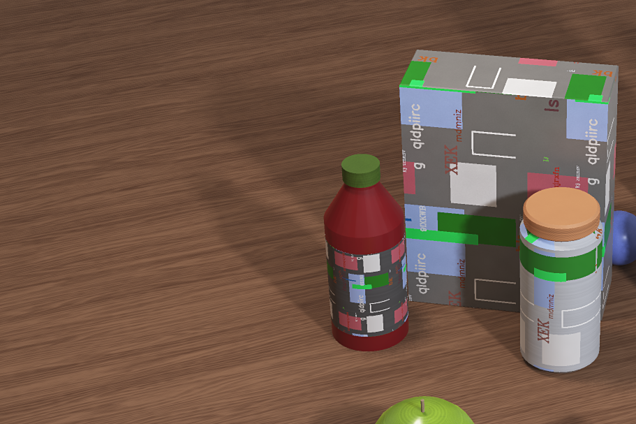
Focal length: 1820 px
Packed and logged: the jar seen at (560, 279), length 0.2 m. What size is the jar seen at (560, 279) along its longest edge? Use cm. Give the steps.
Real size ≈ 20.0 cm (as stated)
No estimate is needed, so the answer is 20.0 cm.
